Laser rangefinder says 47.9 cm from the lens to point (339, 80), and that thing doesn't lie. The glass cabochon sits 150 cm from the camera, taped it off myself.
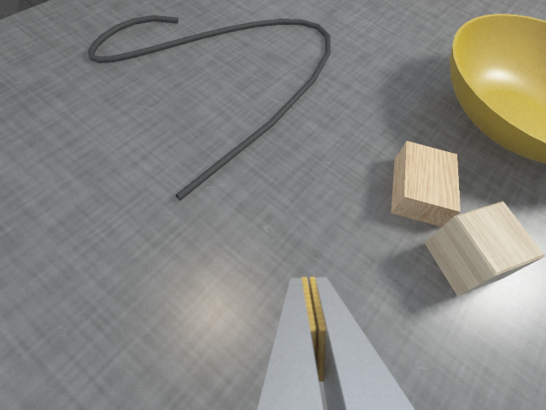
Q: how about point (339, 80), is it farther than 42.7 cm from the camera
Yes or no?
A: Yes.
